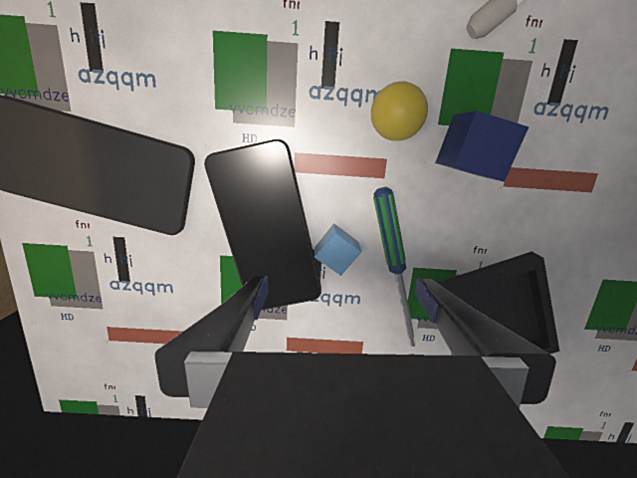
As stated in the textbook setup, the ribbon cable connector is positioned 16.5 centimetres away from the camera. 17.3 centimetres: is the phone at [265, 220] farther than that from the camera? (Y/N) Y.
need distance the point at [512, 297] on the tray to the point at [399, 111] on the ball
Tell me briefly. Roughly 20.3 centimetres in a straight line.
